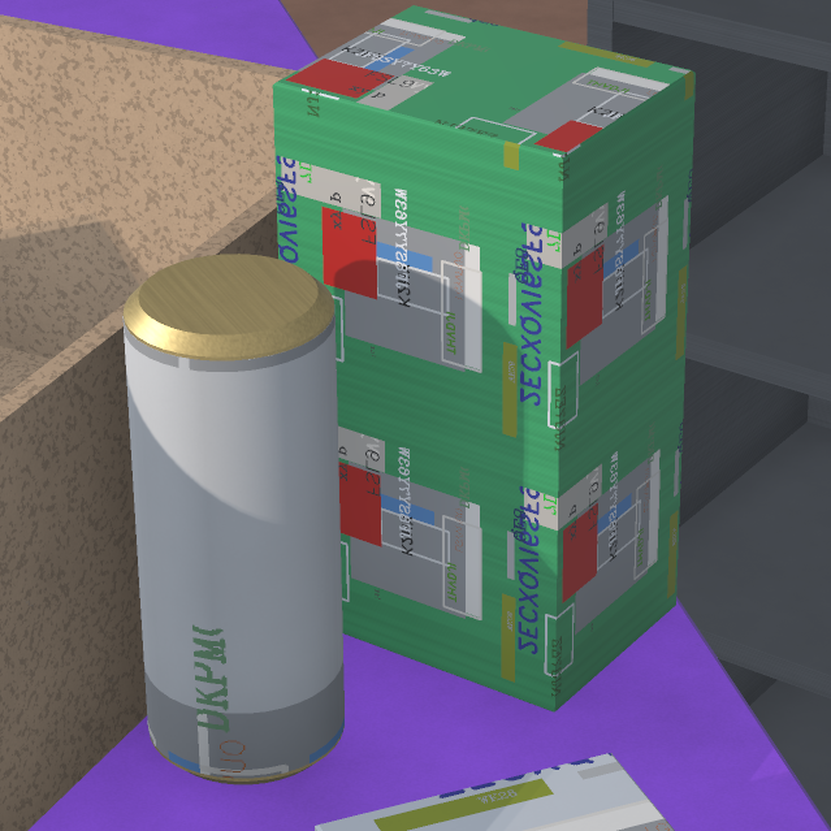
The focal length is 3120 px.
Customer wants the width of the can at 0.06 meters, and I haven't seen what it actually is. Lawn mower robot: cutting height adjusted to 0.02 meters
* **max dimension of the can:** 0.14 meters
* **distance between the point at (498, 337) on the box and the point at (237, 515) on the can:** 0.08 meters
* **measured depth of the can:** 0.78 meters
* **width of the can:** 0.05 meters
